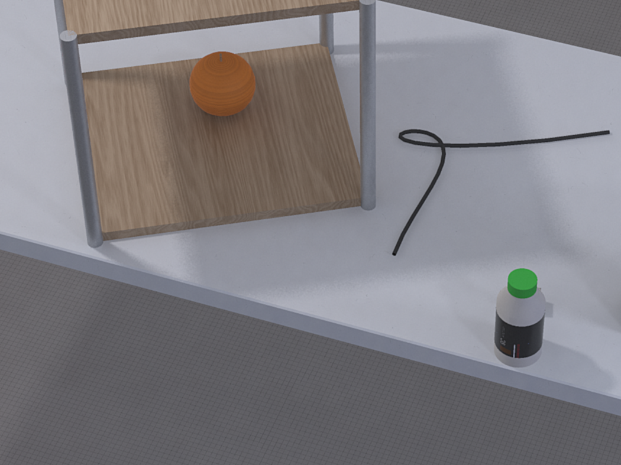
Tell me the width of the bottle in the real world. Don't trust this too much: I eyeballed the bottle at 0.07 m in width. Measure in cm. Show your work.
Distance from the camera ≈ 225.7 cm
Edge pixels: (496, 316), (544, 319)
Span in pixels = √((544 − 496)² + (319 − 316)²) = 48 px
Focal length ≈ 2220 px
Real span = distance from the camera × span in pixels / focal length = 225.7 × 48 / 2220 = 4.9 cm
